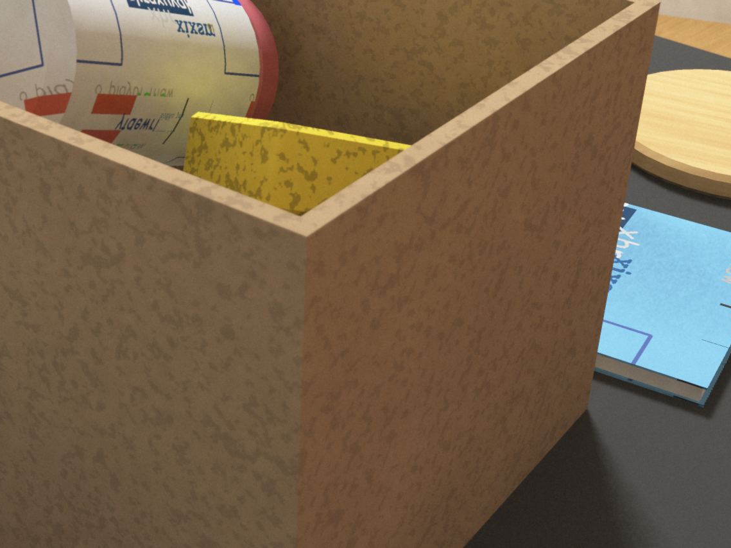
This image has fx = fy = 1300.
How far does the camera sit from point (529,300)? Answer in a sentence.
I'd say 42.2 cm.
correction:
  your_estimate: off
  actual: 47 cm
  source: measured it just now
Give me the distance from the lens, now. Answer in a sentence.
It's 47 cm, as stated.
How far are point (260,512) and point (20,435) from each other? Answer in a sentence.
I get 10.3 cm.
